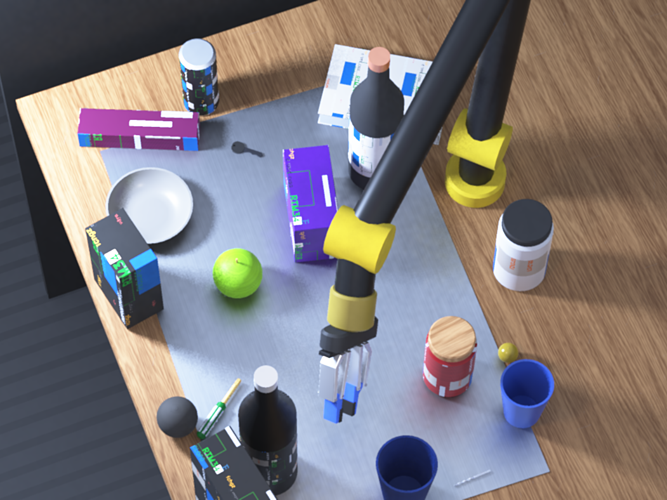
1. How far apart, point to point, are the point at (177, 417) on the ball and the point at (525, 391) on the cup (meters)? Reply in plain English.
The point at (177, 417) on the ball and the point at (525, 391) on the cup are 0.48 m apart.
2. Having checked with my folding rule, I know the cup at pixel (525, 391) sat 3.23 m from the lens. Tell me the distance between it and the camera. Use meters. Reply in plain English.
The cup at pixel (525, 391) has a depth from the camera of 3.23 m.
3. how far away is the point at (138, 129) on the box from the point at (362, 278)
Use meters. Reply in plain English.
Straight-line distance, the point at (138, 129) on the box to the point at (362, 278): 0.56 m.
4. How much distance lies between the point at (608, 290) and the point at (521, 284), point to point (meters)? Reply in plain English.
From the point at (608, 290) to the point at (521, 284) it is 0.13 m.
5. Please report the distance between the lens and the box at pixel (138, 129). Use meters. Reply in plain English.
The depth of the box at pixel (138, 129) is 3.4 m.
